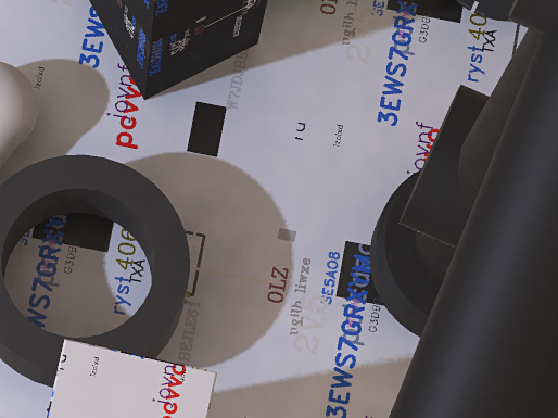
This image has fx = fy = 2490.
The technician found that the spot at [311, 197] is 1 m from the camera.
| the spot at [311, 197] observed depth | 1 m. |
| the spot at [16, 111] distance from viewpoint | 0.97 m. |
